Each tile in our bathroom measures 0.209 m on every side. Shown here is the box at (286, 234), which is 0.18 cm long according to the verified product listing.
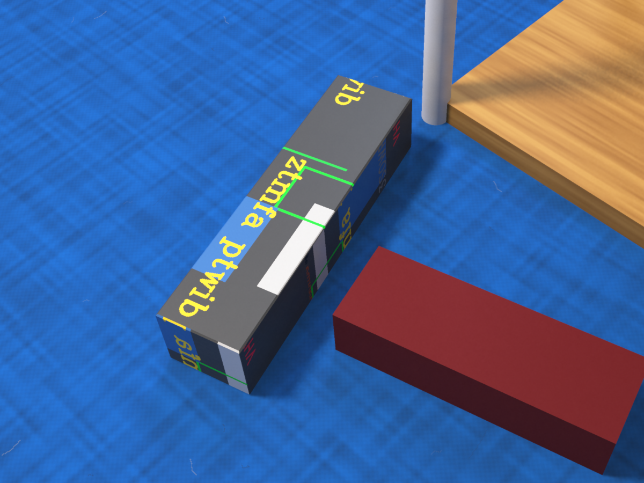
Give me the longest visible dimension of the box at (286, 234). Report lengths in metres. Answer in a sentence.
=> That 0.18 cm doesn't fit this picture. I'd estimate 0.18 m.
